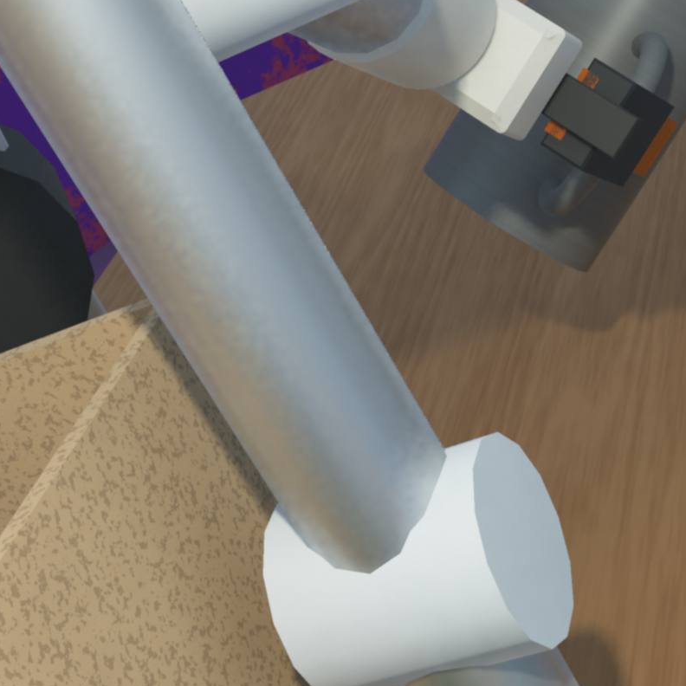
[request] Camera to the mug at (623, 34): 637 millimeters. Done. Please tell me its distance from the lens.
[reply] 637 millimeters
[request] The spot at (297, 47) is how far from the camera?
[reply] 3917 millimeters
